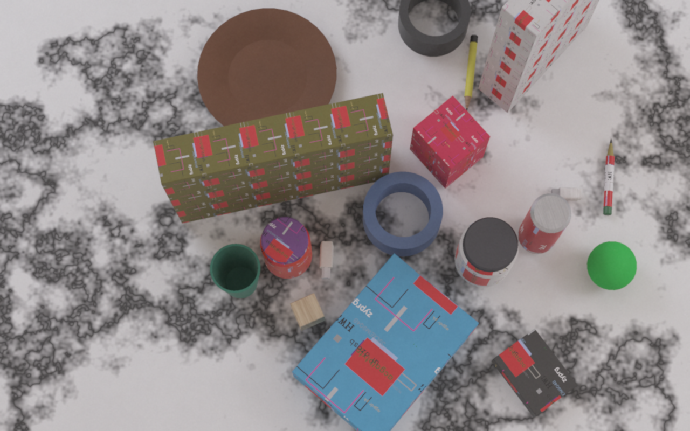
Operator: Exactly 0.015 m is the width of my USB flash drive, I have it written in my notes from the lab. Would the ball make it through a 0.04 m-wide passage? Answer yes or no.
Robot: no
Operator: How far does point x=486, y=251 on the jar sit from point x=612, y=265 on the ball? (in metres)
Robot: 0.18
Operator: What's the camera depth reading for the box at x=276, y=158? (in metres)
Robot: 1.59
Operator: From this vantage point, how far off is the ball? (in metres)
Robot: 1.7
